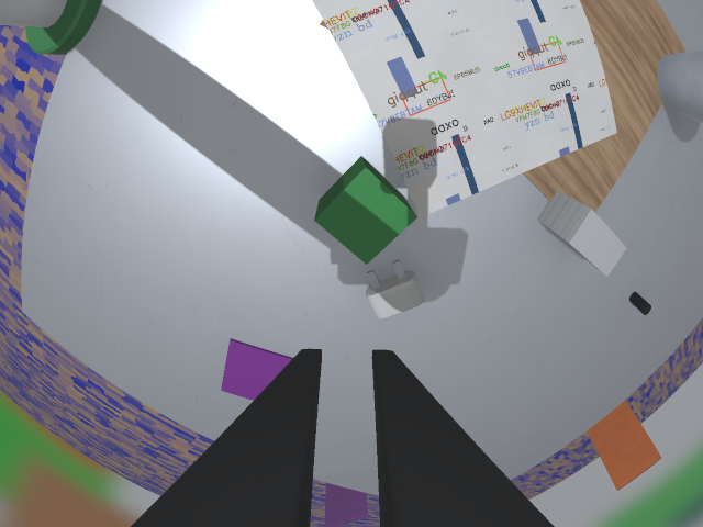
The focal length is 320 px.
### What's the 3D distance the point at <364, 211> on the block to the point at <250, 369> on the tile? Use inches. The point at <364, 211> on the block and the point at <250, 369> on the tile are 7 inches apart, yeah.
7 inches.

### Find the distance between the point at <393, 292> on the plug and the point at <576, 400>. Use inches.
About 13 inches.

